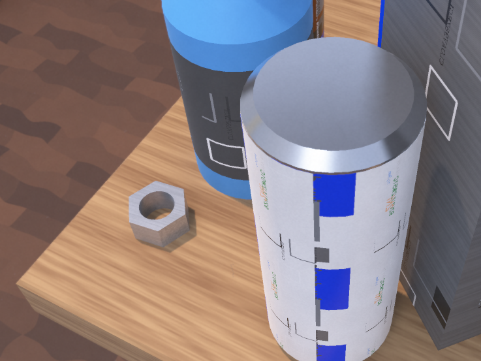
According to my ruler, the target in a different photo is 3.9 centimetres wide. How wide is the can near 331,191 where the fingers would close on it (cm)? 5.1 centimetres.
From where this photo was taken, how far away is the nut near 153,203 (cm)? 33.5 centimetres.
